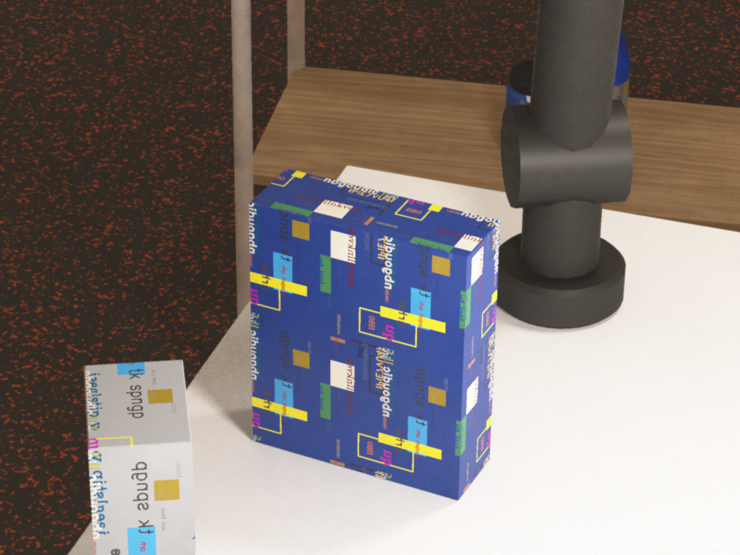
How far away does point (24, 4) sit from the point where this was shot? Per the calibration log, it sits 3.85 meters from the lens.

3.85 meters

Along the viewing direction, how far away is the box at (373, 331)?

1.7 meters

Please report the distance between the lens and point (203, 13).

3.83 meters

